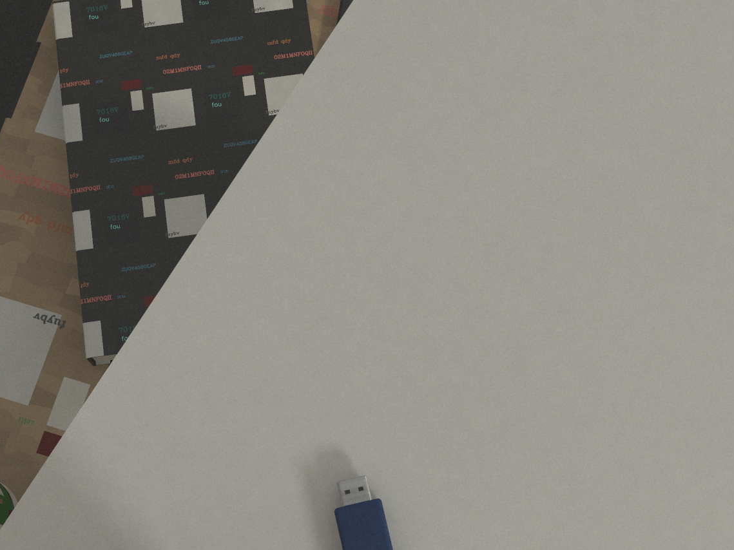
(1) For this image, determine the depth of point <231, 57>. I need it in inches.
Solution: 36.1 inches
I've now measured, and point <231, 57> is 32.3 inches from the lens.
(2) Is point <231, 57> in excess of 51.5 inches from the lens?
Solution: no
